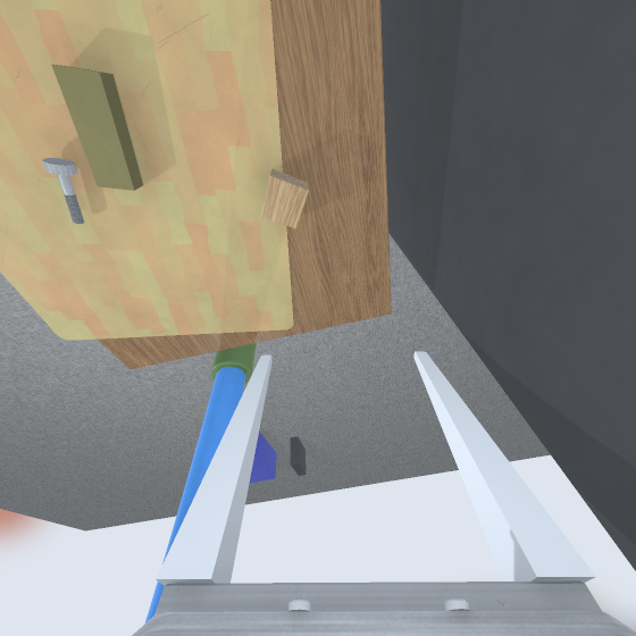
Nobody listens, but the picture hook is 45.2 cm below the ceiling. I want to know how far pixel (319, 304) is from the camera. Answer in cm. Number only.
49.5
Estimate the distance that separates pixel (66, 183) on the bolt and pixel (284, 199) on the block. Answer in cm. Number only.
26.6
